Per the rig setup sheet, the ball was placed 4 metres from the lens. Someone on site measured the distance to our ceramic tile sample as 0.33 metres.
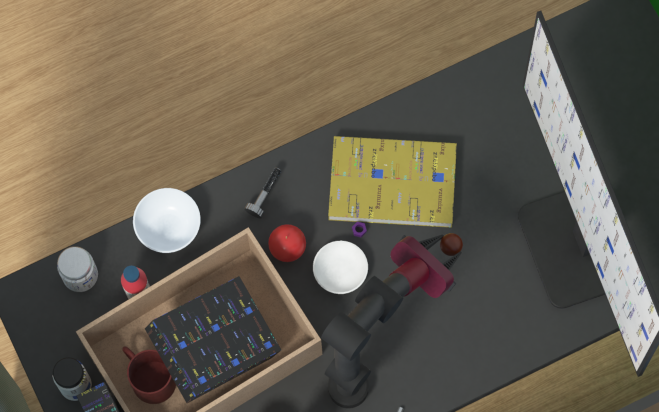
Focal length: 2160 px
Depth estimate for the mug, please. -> roughly 4.11 metres
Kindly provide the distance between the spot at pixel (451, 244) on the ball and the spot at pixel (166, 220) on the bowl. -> roughly 0.58 metres
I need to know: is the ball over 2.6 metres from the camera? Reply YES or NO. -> YES
